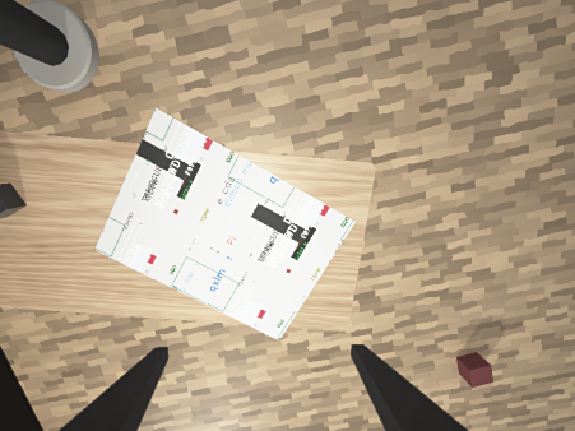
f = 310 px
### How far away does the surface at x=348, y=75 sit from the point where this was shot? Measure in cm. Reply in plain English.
Seen from the camera, the surface at x=348, y=75 lies at a depth of 40.3 centimeters.

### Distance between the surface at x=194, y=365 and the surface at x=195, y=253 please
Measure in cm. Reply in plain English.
The Euclidean distance from the surface at x=194, y=365 to the surface at x=195, y=253 measures 18.3 centimeters.

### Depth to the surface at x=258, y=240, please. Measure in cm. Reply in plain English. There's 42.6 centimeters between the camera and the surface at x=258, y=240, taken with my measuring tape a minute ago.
The surface at x=258, y=240 is at a depth of 42.6 centimeters.

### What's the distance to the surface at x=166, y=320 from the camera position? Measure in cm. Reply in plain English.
The range from the camera to the surface at x=166, y=320 is 43.4 centimeters.

